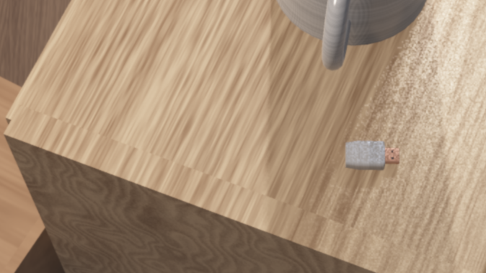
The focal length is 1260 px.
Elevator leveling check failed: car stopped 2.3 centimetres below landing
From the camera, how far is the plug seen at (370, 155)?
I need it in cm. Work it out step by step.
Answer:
Physical size ≈ 1.4 cm
Endpoints: (372, 141), (372, 169)
Size in the image = 169 - 141 = 28 px
Depth = focal length · physical size / size in the image = 1260 · 1.4 / 28 = 63.0 cm
